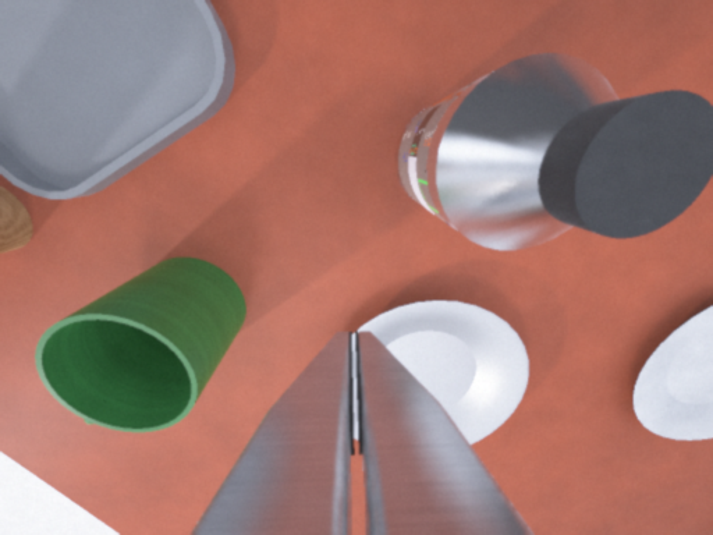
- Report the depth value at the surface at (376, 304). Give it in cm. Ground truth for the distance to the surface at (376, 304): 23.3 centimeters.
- 23.3 centimeters
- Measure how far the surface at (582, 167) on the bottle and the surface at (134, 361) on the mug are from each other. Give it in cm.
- roughly 26.6 centimeters
